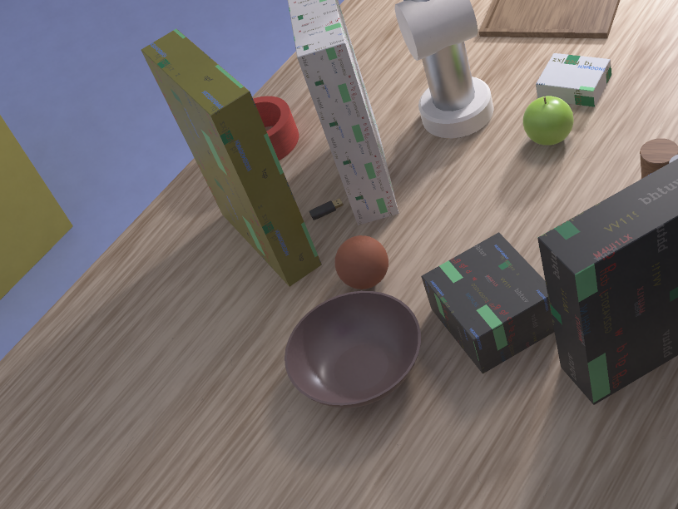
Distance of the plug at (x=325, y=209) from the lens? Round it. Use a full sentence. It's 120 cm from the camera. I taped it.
The distance from the camera to the plug at (x=325, y=209) is 120 cm.

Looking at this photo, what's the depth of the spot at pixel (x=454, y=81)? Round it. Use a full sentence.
The depth of the spot at pixel (x=454, y=81) is 119 cm.

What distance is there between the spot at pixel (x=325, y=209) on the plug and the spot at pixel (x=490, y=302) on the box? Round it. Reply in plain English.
Straight-line distance, the spot at pixel (x=325, y=209) on the plug to the spot at pixel (x=490, y=302) on the box: 29 cm.

